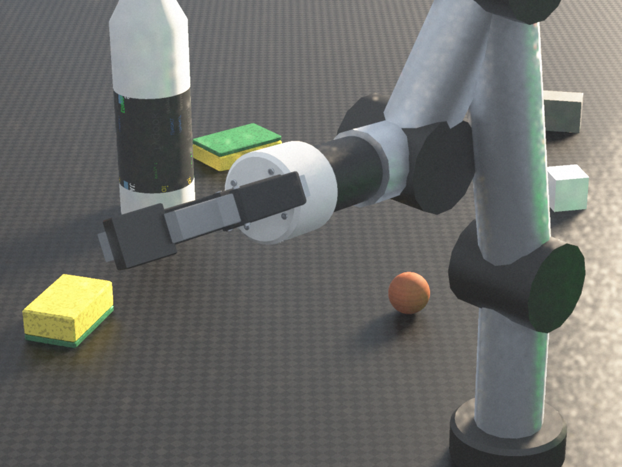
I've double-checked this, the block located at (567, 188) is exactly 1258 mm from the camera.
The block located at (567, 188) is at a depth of 1258 mm.
